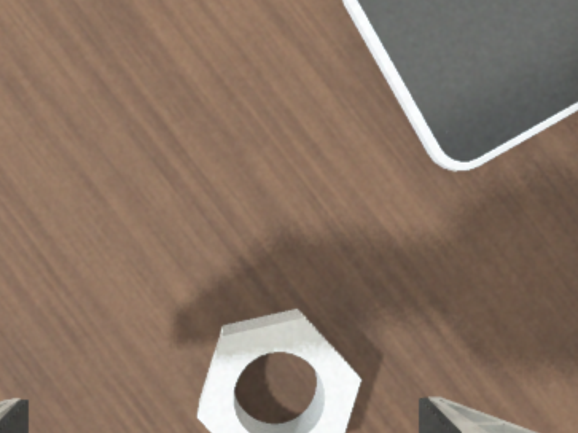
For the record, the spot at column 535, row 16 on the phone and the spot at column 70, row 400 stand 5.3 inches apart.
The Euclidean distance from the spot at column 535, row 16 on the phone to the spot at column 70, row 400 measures 5.3 inches.
